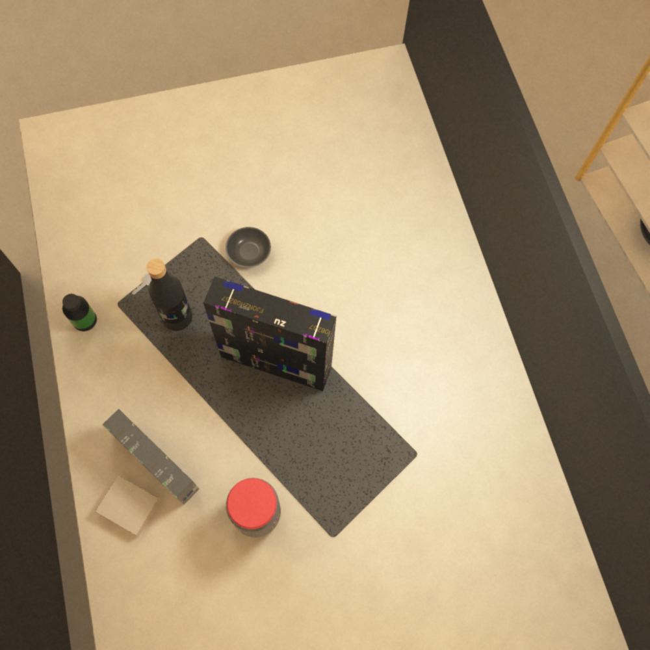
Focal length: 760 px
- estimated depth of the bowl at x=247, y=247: 5 feet
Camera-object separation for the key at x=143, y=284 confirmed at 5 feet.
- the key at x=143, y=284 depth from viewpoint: 5 feet
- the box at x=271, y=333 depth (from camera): 4 feet
